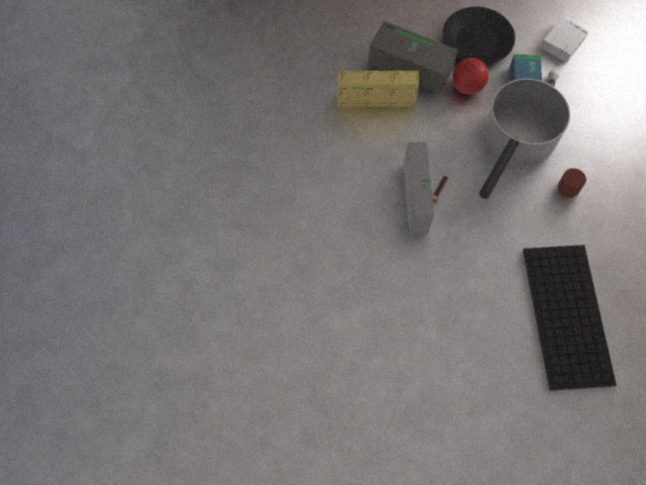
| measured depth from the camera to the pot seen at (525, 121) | 1.73 metres |
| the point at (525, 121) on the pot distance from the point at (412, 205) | 0.39 metres |
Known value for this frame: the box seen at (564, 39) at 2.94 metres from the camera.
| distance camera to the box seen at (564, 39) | 2.94 metres |
